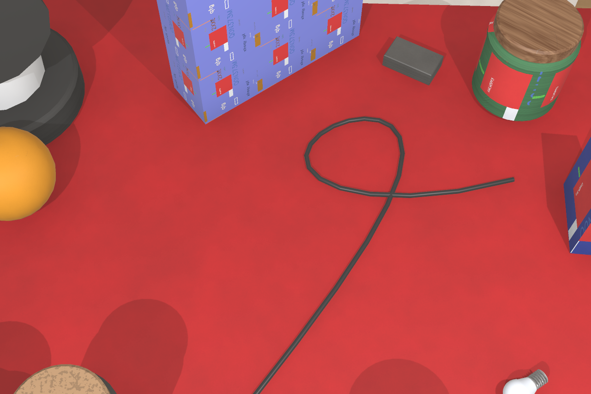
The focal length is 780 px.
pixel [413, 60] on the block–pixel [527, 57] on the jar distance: 5 in
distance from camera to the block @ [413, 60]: 29 in
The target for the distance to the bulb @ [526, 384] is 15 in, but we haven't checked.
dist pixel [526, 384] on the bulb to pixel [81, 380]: 13 in
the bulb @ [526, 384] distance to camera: 23 in
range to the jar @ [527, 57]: 26 in
